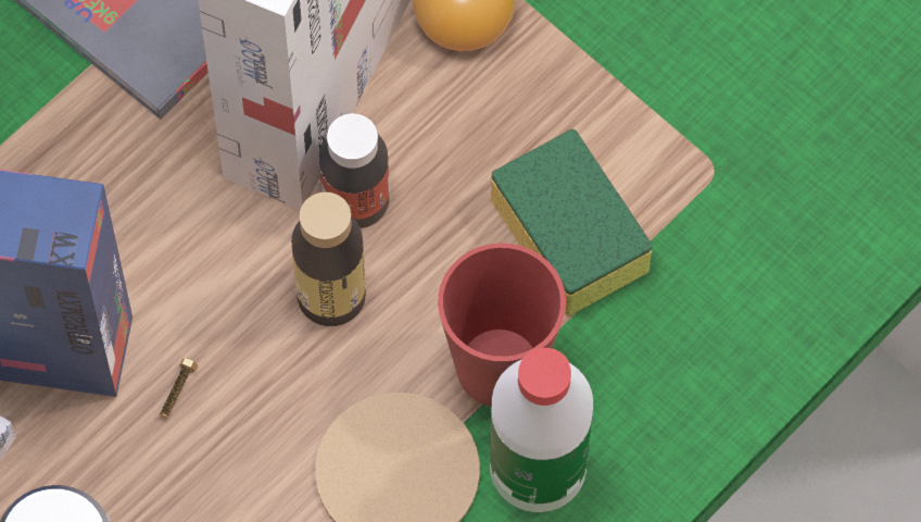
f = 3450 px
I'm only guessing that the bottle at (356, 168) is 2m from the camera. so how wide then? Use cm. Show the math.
Depth ≈ 209.0 cm
Opposite edges: (321, 172), (388, 170)
Apparent size = √((388 - 321)² + (172 - 170)²) = 67 px
Physical size = depth · apparent size / focal length = 209.0 · 67 / 3450 = 4.1 cm
